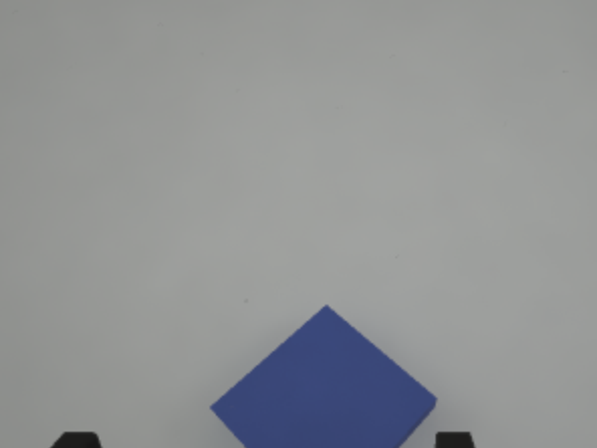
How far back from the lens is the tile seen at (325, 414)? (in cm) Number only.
15
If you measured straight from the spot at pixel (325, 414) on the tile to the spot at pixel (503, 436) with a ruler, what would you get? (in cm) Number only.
6
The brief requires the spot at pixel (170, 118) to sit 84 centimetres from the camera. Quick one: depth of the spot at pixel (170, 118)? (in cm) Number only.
27
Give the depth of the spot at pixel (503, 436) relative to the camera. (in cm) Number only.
15
